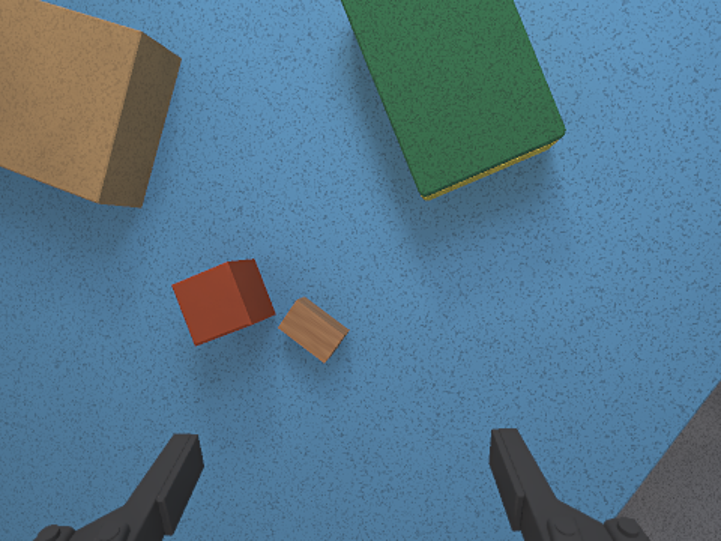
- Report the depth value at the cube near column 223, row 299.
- around 22.9 centimeters
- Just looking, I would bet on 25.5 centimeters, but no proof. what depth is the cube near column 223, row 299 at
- around 22.9 centimeters
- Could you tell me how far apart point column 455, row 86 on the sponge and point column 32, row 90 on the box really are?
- around 22.7 centimeters
